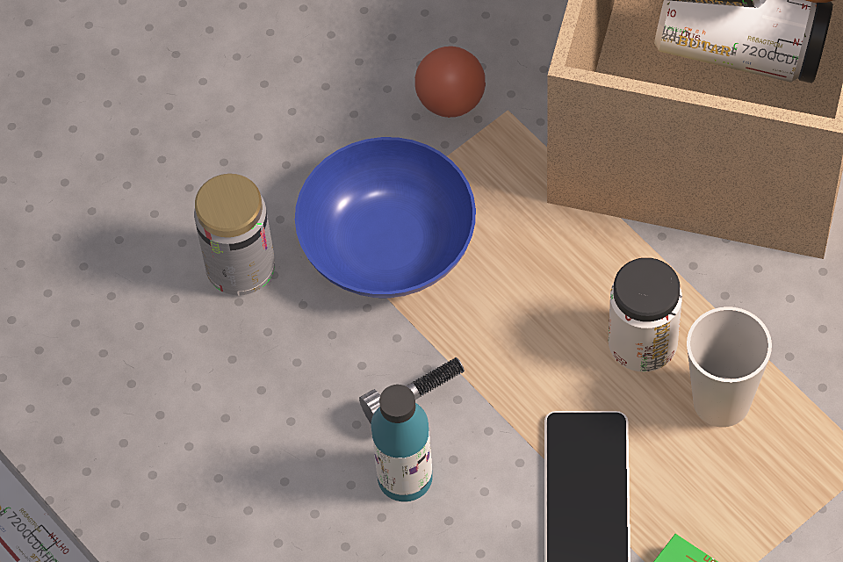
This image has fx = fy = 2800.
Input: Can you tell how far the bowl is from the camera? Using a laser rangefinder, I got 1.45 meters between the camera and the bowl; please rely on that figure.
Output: 1.45 meters.
